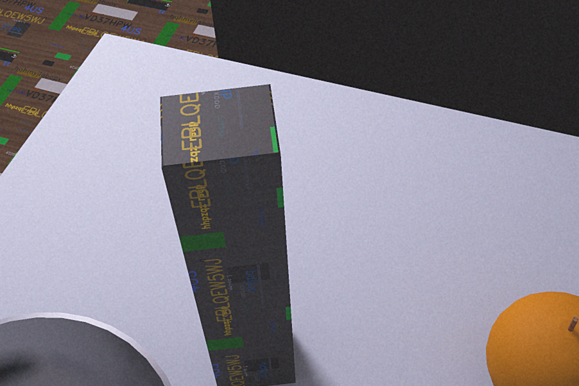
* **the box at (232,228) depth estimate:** 0.32m
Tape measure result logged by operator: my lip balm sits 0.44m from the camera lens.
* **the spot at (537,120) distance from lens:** 0.83m
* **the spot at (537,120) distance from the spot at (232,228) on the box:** 0.59m
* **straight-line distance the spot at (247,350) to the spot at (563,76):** 0.51m
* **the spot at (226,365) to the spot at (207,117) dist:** 0.17m
